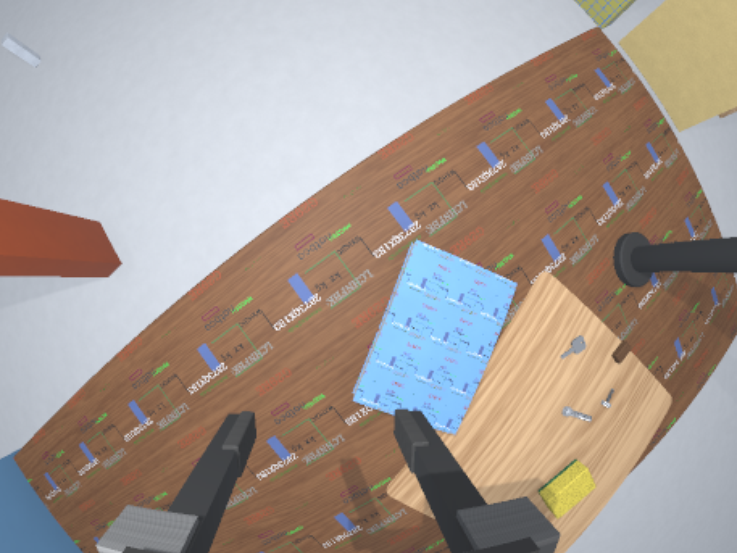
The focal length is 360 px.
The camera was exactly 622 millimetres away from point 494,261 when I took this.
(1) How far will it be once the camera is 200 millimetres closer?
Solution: 422 millimetres
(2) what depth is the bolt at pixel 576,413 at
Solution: 613 millimetres
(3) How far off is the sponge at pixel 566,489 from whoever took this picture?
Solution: 572 millimetres
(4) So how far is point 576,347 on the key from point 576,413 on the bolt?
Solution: 135 millimetres
